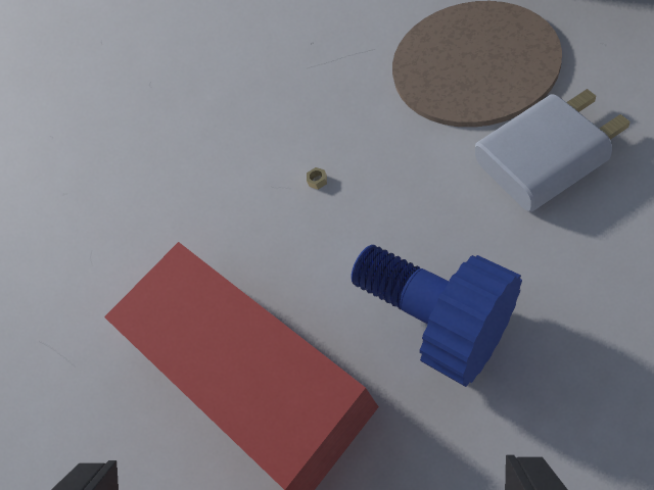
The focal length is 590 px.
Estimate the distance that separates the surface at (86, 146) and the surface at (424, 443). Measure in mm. 267 mm
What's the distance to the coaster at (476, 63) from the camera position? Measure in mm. 320 mm
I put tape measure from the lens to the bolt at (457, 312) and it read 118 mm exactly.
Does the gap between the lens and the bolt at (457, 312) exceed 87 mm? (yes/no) Yes
